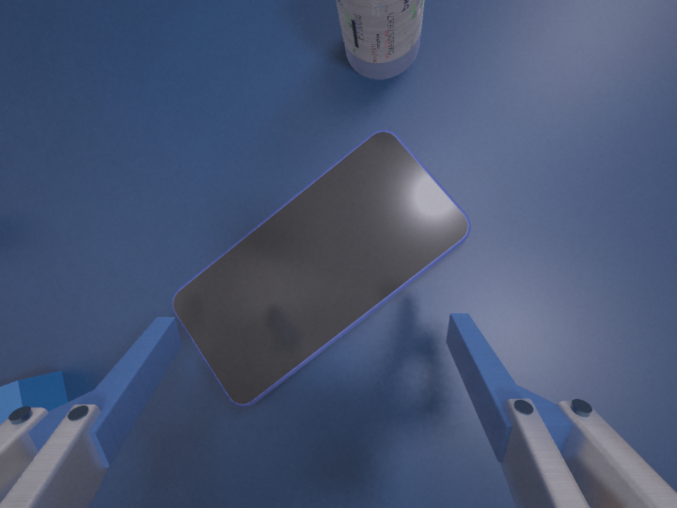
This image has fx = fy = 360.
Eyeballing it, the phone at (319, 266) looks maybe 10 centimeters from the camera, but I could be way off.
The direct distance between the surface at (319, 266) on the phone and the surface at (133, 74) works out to 18.1 centimeters.
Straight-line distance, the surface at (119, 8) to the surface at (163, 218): 15.2 centimeters.
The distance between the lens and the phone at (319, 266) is 19.2 centimeters.
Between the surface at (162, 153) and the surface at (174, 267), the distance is 7.3 centimeters.
